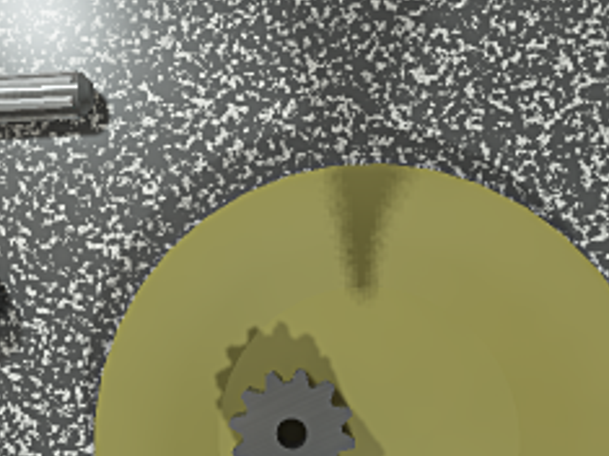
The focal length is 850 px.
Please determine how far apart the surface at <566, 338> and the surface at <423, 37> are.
10.4 cm
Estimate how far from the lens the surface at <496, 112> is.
27.9 cm
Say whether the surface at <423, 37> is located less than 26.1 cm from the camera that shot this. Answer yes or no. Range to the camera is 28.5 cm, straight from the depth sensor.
no
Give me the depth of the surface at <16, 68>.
28.4 cm
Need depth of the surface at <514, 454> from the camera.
26.4 cm
